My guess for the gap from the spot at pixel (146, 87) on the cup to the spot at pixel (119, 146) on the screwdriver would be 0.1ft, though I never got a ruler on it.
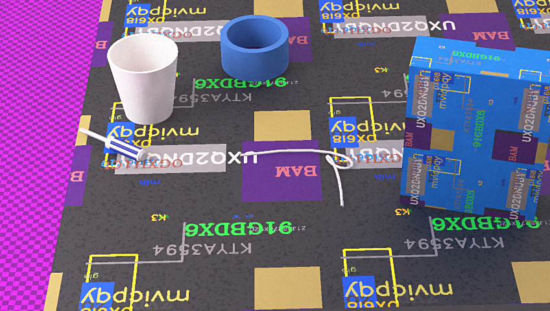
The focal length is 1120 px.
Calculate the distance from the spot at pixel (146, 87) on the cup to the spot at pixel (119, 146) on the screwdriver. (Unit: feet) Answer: 0.3
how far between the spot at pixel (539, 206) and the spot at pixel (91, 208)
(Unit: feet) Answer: 1.7
